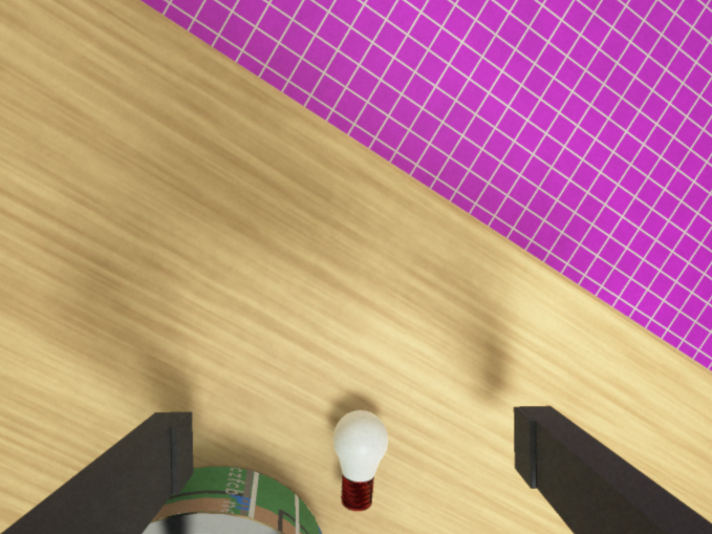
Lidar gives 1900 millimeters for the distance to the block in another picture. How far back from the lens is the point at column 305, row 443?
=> Somewhere near 180 millimeters.
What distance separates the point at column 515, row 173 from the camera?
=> It's roughly 876 millimeters from the lens.
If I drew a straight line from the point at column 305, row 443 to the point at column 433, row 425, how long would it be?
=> ~50 millimeters
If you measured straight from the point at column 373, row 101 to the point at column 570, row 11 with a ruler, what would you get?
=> About 389 millimeters, straight-line.
